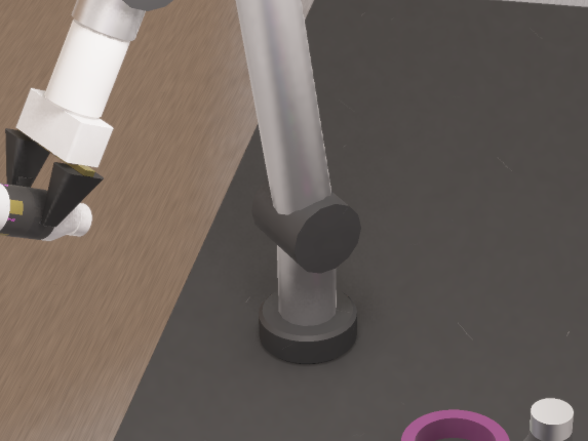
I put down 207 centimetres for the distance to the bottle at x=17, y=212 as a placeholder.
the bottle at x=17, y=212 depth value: 169 centimetres.
